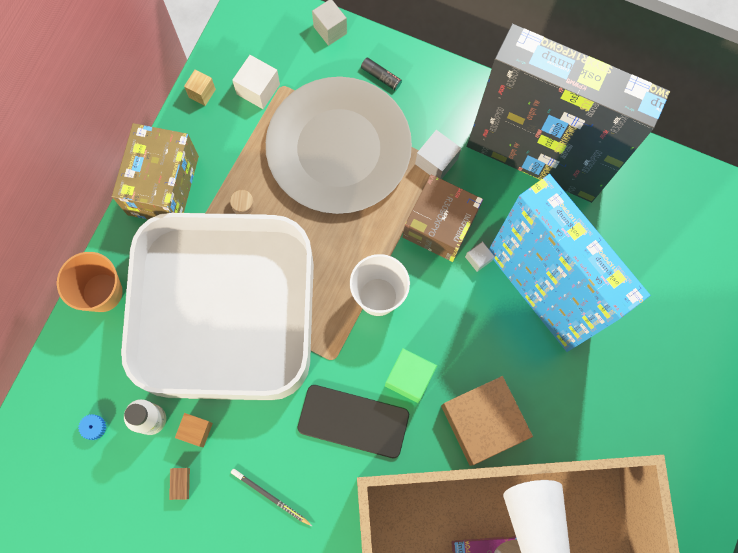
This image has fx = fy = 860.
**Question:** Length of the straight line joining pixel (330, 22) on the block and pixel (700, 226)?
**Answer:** 68 cm.

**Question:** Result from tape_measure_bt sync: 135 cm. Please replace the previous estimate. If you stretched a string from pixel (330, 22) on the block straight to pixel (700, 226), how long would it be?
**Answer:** 135 cm.

